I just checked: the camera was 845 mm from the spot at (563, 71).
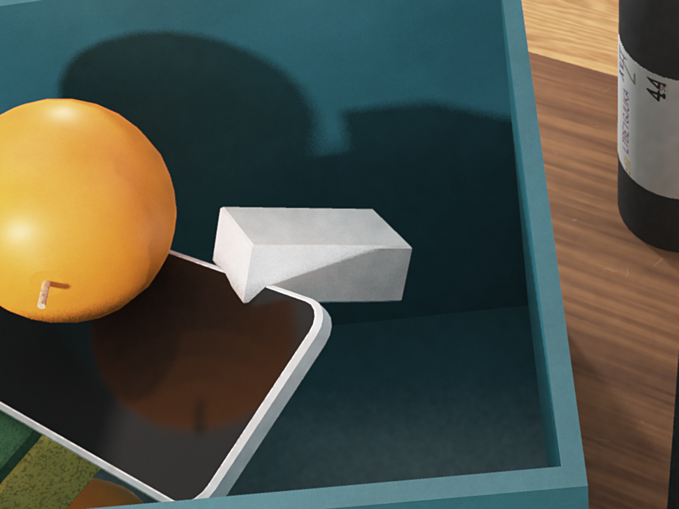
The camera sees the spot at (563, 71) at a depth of 845 mm.
